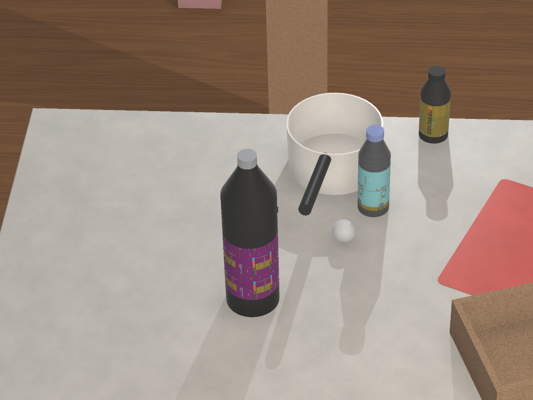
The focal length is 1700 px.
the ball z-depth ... 2.86 m
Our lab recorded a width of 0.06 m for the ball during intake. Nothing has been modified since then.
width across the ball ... 0.06 m
